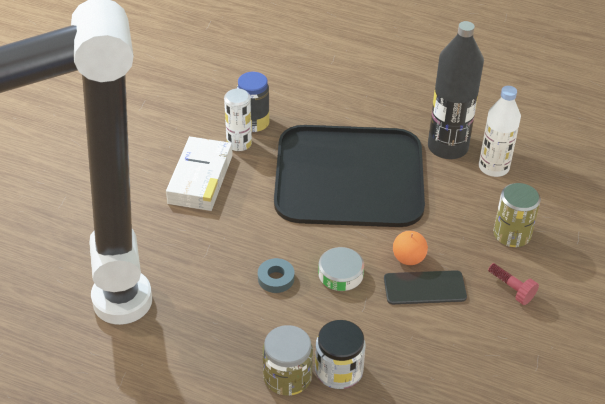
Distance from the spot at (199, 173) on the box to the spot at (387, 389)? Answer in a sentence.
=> A straight line from the spot at (199, 173) on the box to the spot at (387, 389) would be 0.6 metres long.
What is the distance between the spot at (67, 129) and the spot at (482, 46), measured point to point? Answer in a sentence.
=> Between the spot at (67, 129) and the spot at (482, 46), the distance is 0.98 metres.
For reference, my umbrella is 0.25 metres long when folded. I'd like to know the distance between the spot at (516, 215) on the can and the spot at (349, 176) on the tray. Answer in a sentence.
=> A string stretched from the spot at (516, 215) on the can to the spot at (349, 176) on the tray would measure 0.37 metres.
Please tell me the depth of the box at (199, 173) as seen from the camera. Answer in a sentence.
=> Seen from the camera, the box at (199, 173) lies at a depth of 2.08 metres.
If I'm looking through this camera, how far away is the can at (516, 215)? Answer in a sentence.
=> The camera sees the can at (516, 215) at a depth of 1.94 metres.
